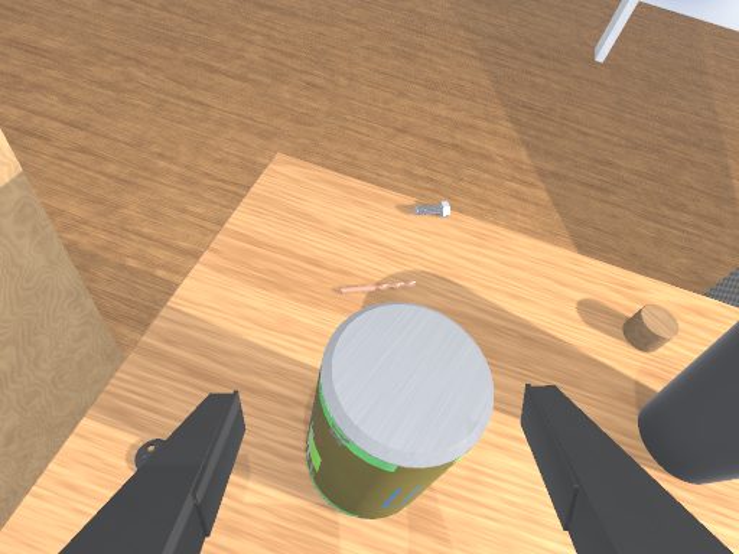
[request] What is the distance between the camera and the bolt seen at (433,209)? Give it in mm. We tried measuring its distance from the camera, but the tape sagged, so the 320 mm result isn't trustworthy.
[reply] Roughly 403 mm.
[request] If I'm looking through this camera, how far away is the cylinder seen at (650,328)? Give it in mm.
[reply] Its depth is about 342 mm.
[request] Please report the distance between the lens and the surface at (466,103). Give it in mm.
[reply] Depth: 2328 mm.
